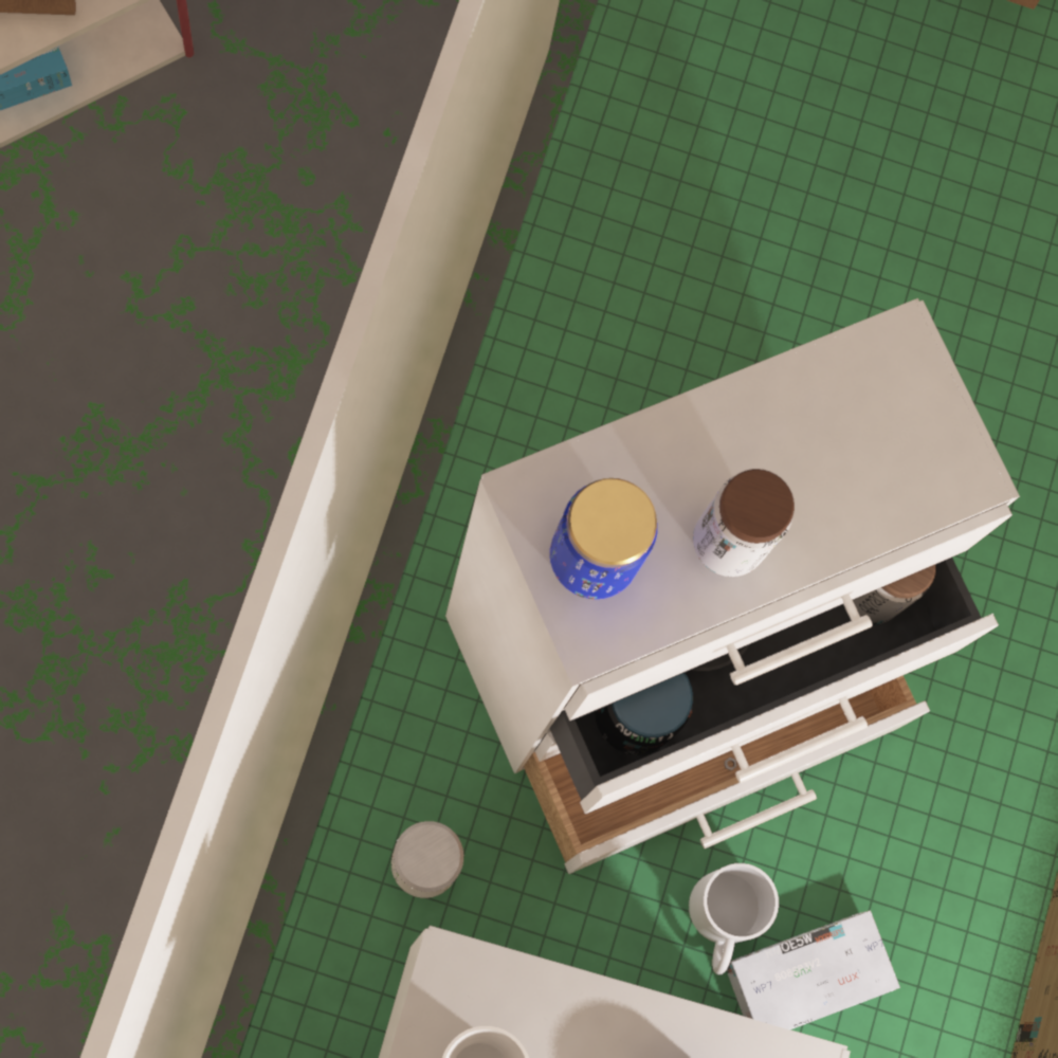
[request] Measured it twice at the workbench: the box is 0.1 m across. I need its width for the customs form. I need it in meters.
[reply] 0.1
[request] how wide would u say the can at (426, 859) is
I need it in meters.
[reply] 0.1
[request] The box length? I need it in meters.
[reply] 0.2
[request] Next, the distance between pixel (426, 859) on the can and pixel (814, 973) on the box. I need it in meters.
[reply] 0.5
